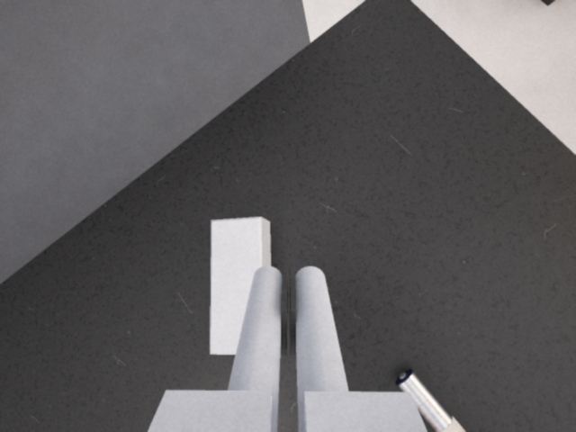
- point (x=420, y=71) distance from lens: 0.231 m
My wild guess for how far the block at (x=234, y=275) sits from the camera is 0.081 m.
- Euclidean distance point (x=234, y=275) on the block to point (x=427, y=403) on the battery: 0.137 m
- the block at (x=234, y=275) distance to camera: 0.207 m
